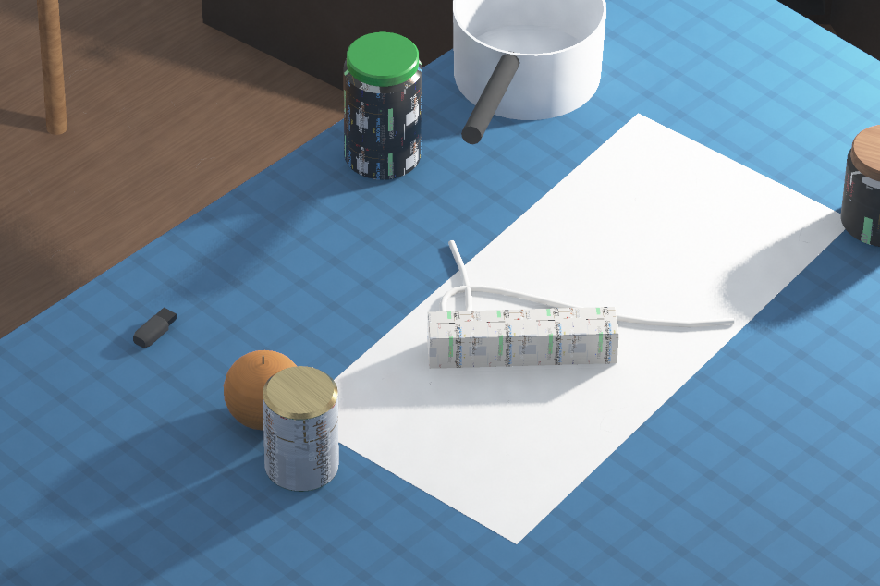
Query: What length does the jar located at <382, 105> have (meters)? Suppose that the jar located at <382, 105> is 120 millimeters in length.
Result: 0.12 m
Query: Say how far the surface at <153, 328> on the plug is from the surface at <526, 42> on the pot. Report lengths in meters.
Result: 0.46 m
